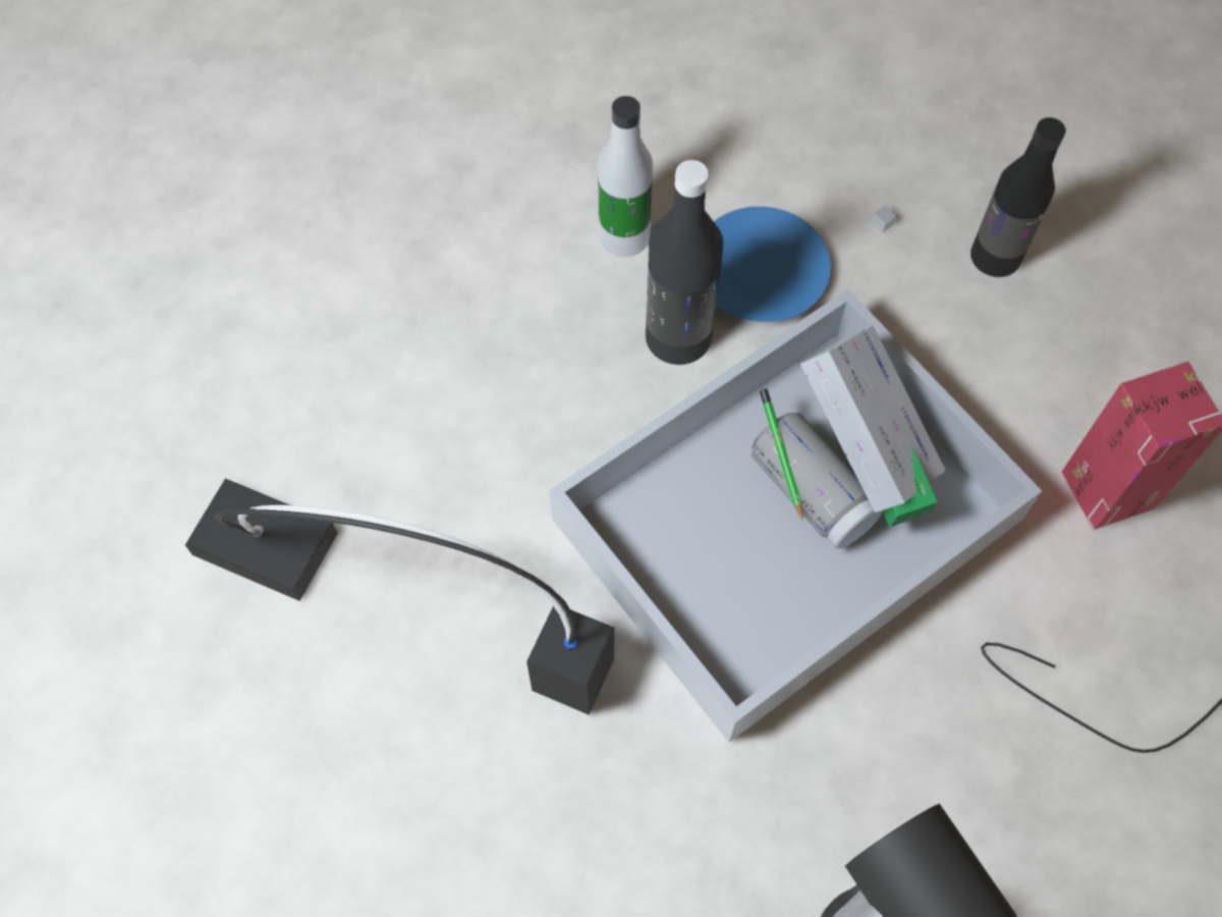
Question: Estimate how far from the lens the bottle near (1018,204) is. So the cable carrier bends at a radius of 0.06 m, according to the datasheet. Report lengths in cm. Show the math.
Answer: Actual size: about 5.8 cm
Opposite edges: (997, 185), (1047, 208)
Apparent size = sqrt((1047 - 997)^2 + (208 - 185)^2) = 55 px
Focal length: about 1420 px
Distance from the camera = focal length * actual size / apparent size = 1420 * 5.8 / 55 = 149.7 cm
